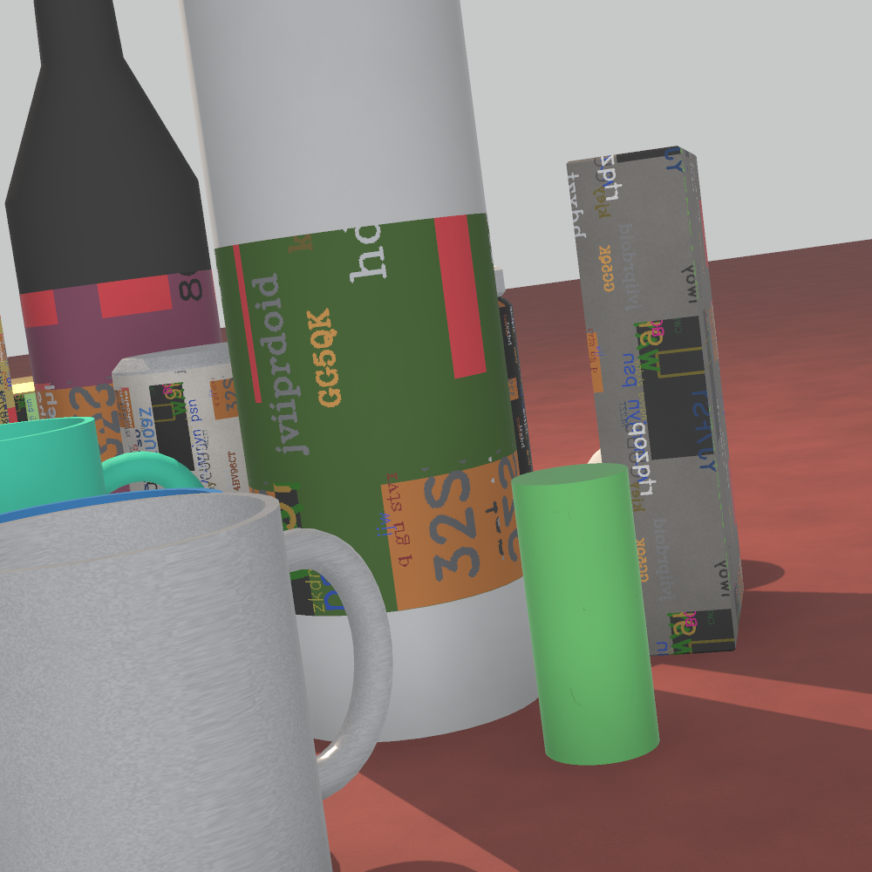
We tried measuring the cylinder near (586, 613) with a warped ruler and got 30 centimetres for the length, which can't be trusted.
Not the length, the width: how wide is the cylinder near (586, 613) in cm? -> 3.2 centimetres
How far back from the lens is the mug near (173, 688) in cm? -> 29.9 centimetres
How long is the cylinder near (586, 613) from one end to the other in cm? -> 8.3 centimetres
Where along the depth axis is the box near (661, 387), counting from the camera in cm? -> 50.8 centimetres
